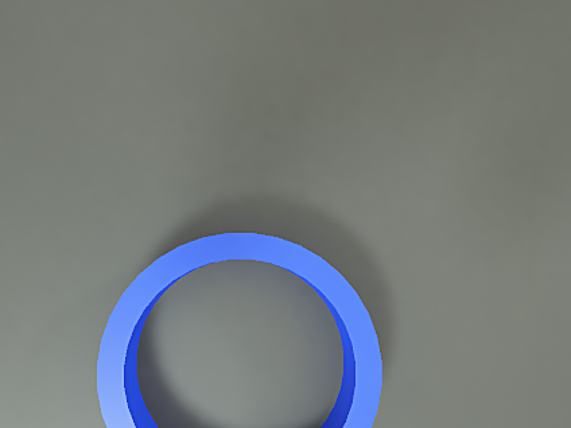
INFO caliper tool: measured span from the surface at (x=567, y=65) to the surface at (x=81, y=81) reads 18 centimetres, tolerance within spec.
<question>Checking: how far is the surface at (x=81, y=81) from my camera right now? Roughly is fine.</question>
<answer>22 centimetres</answer>
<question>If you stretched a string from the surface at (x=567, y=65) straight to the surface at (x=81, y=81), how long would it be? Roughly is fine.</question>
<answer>18 centimetres</answer>
